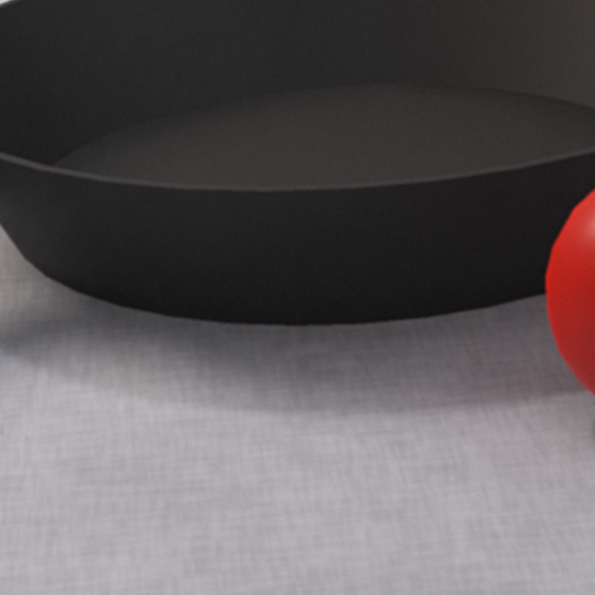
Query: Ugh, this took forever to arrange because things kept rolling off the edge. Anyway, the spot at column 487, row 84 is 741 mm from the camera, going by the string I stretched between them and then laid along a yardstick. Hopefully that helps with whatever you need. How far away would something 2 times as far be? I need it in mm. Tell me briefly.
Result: That would be 1482 mm.
